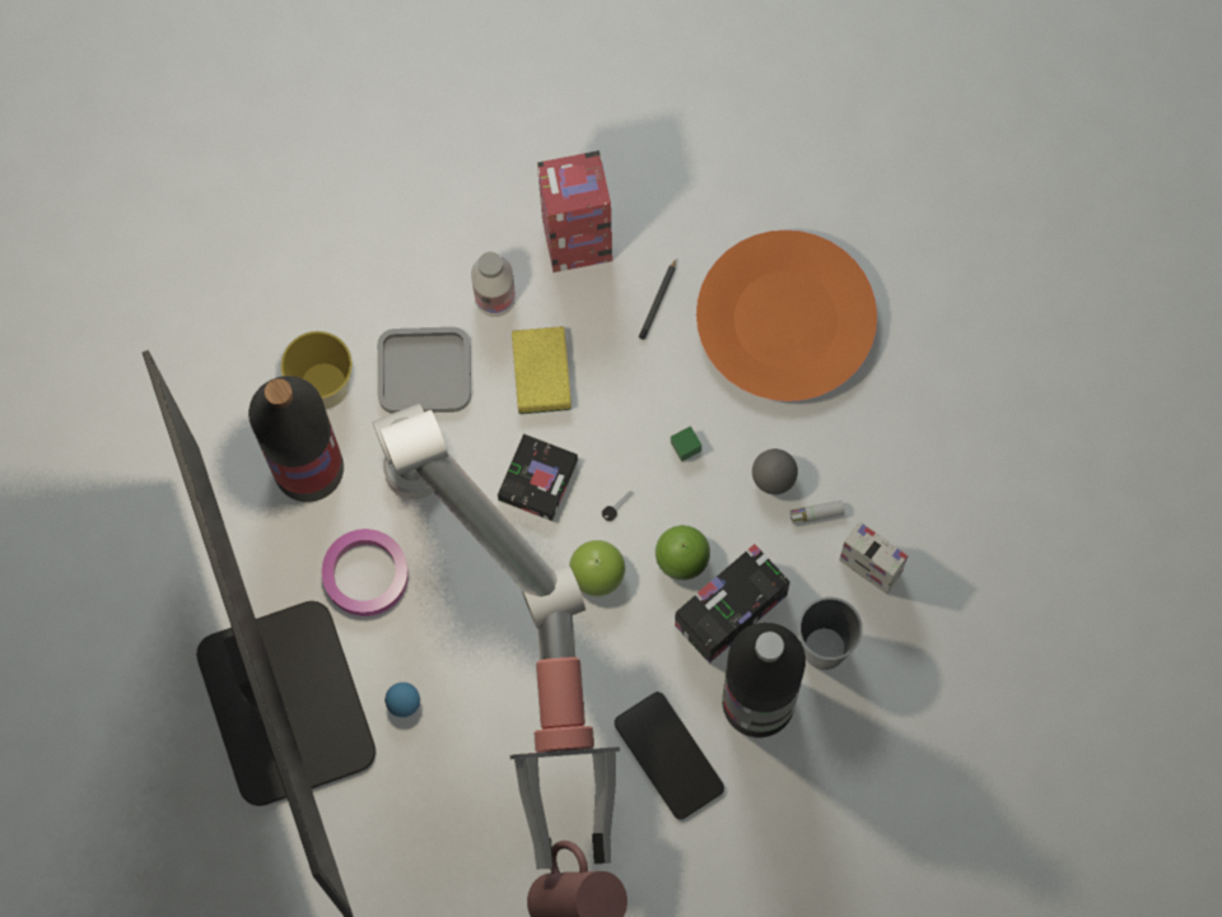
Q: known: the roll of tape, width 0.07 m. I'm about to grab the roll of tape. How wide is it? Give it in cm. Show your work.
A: Actual span ≈ 7.0 cm, as given
Answer: 7.0 cm
